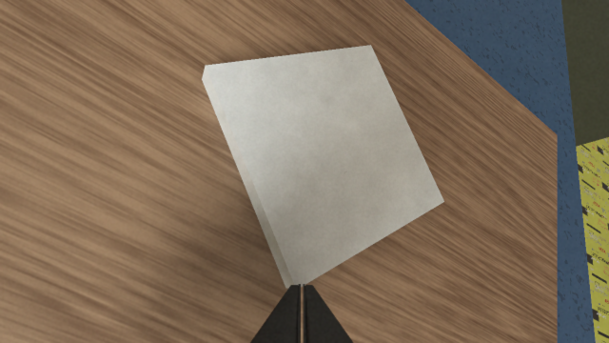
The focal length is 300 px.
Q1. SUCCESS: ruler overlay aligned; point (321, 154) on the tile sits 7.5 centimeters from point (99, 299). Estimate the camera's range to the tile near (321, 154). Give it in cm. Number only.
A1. 10.5

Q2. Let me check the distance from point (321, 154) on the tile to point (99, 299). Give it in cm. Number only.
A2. 7.5

